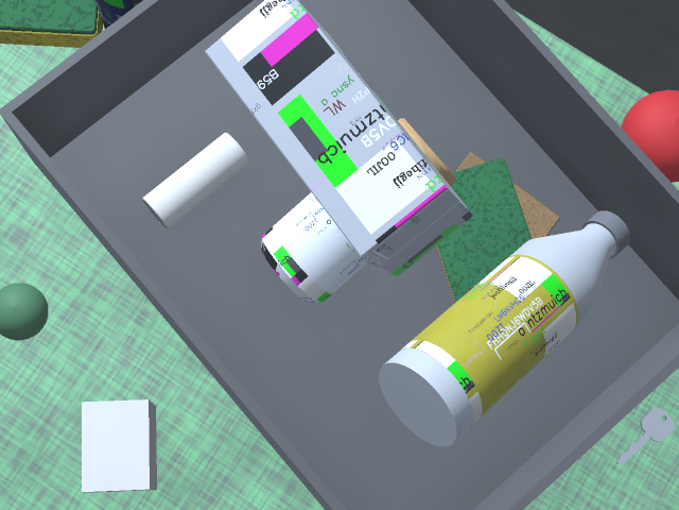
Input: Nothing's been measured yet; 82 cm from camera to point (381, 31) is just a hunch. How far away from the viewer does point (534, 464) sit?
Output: 81.3 cm
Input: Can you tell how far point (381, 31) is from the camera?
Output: 91.2 cm
